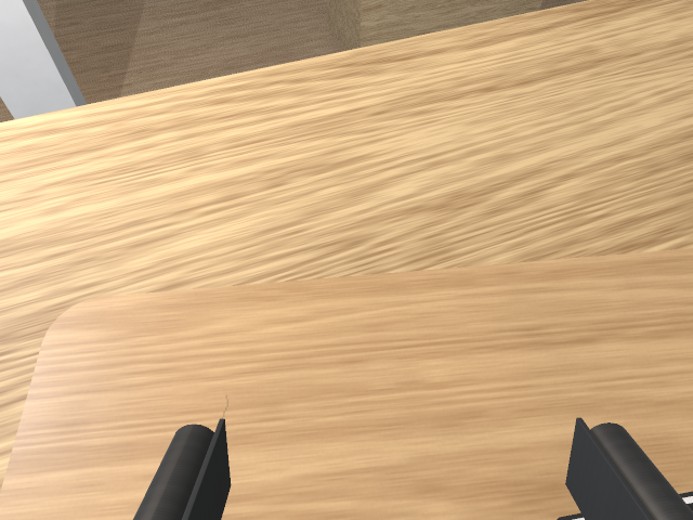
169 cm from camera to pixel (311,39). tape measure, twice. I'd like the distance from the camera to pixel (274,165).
About 16.3 cm
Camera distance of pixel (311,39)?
169 cm
